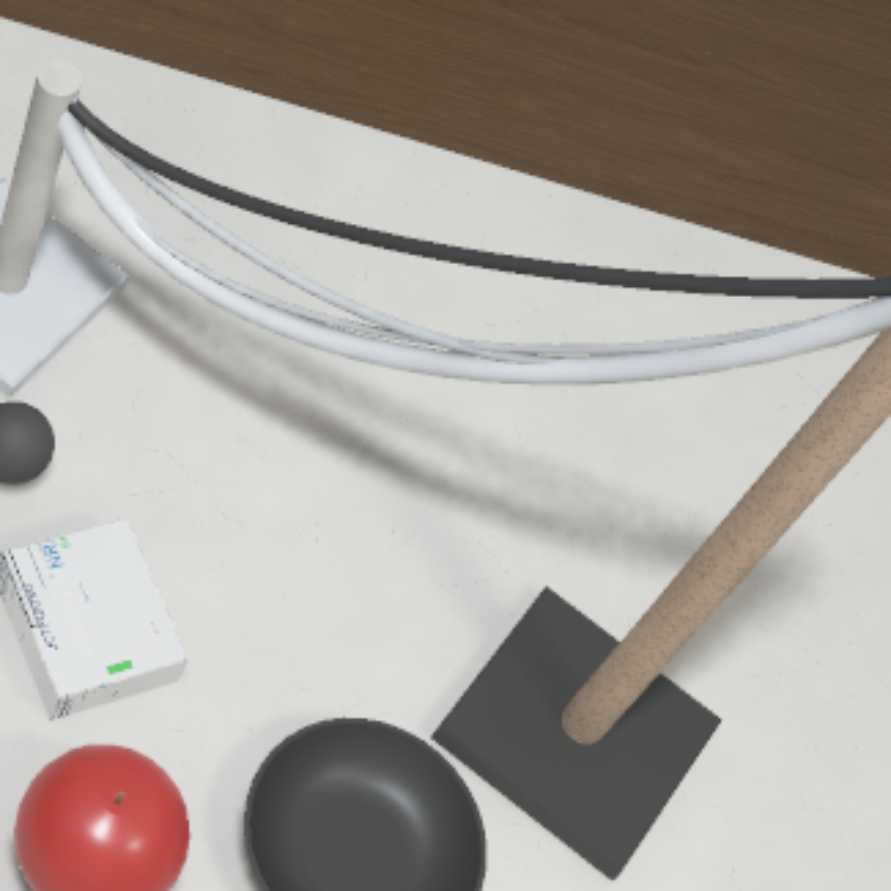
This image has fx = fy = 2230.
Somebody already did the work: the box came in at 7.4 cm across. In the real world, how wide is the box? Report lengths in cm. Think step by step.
Physical size ≈ 7.4 cm (as stated)
Answer: 7.4 cm
